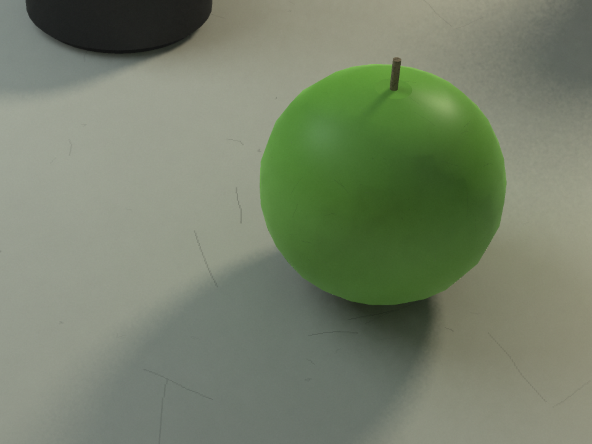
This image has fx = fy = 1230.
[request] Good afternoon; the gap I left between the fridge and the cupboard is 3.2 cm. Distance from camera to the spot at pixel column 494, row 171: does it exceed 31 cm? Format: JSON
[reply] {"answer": true}
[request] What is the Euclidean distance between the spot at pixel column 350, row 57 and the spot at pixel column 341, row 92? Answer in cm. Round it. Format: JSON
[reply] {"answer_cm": 15}
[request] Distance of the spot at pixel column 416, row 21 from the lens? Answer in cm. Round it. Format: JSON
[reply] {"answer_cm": 55}
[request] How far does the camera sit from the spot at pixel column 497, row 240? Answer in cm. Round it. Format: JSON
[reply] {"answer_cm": 43}
